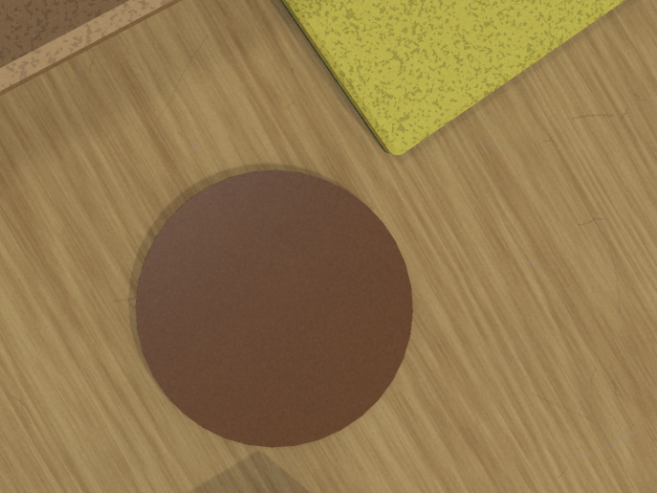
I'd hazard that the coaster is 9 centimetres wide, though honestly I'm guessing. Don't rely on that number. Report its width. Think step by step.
Depth: about 124.2 cm
Edges: (136, 308), (412, 308)
Apparent span = 412 - 136 = 276 px
Focal length: about 3780 px
True span = depth * apparent span / focal length = 124.2 * 276 / 3780 = 9.1 cm
